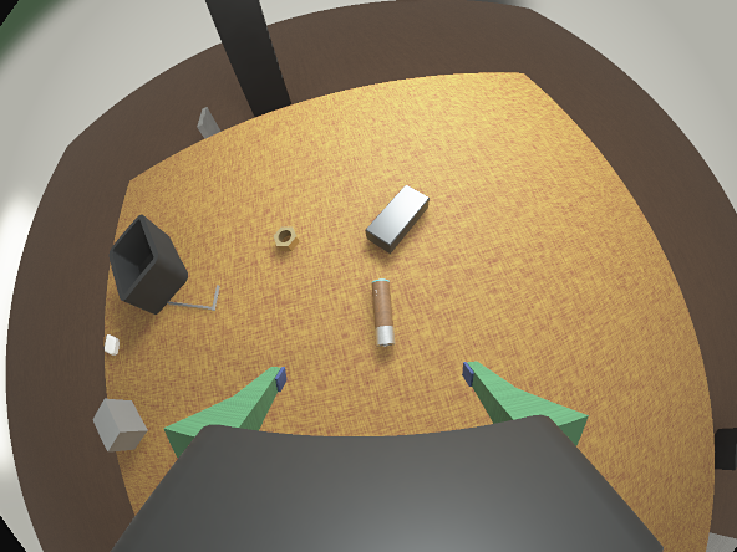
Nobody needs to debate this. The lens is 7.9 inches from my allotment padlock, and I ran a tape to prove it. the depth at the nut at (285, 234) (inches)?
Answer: about 12.8 inches
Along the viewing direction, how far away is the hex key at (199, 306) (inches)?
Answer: about 11.9 inches
